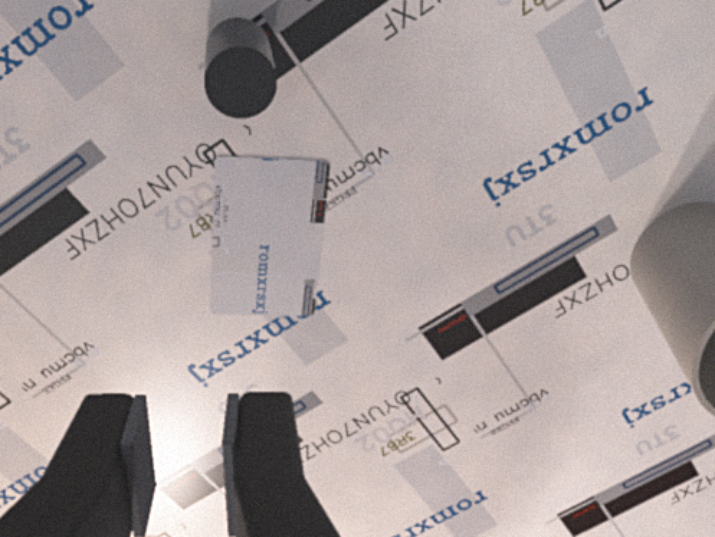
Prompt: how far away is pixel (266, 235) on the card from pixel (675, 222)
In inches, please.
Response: about 8 inches

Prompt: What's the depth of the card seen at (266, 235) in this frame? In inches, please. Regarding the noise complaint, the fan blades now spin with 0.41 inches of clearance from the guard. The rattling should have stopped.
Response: about 15 inches

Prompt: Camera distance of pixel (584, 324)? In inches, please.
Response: about 17 inches

